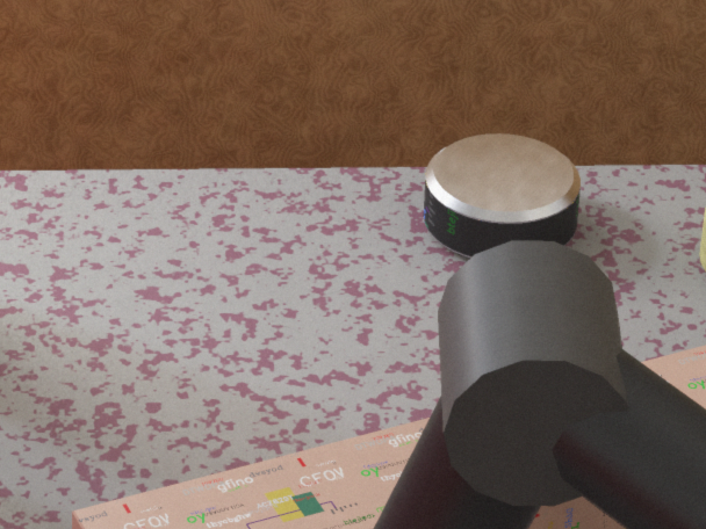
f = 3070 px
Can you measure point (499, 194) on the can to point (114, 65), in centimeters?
About 33.1 centimetres
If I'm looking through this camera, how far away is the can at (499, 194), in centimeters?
About 166.2 centimetres
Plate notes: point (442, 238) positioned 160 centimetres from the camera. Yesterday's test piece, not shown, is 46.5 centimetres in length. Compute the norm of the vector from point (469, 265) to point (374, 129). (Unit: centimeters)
About 92.9 centimetres
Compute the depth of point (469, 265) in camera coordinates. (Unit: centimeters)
About 91.9 centimetres
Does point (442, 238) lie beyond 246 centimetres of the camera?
No
